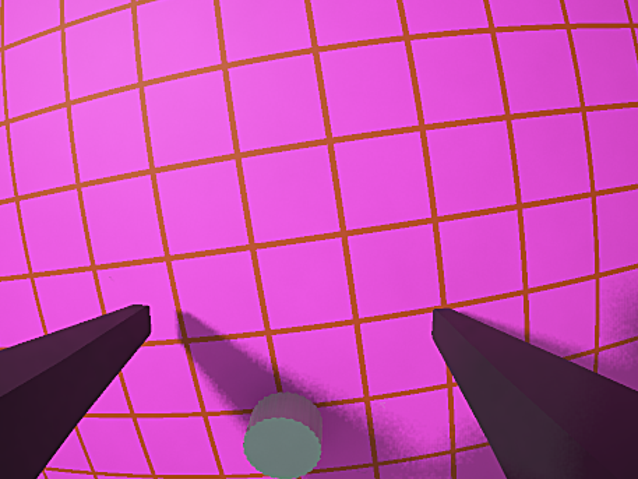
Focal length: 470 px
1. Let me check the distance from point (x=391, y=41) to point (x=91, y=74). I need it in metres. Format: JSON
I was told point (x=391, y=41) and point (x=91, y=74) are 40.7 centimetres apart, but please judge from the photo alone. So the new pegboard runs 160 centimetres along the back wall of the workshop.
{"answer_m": 0.118}
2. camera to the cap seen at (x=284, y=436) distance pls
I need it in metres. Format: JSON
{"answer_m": 0.162}
